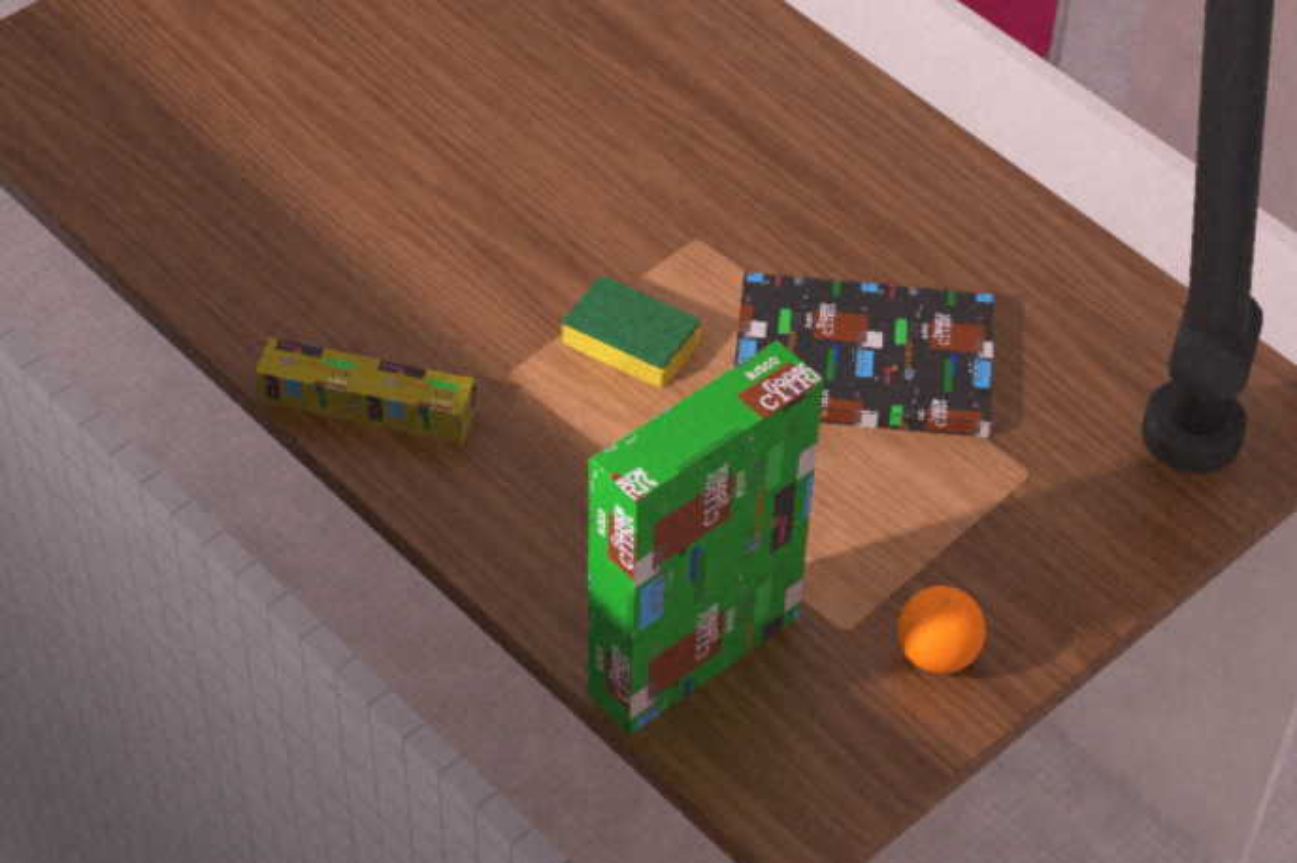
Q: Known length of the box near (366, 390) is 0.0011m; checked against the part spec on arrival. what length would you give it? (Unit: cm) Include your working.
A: 0.0011m can't be right, so I'll go by the picture.
Distance ≈ 246.7 cm
Opposite edges: (257, 368), (473, 412)
Apparent size = √((473 - 257)² + (412 - 368)²) = 220 px
Focal length ≈ 2730 px
True size = distance × apparent size / focal length = 246.7 × 220 / 2730 = 19.9 cm
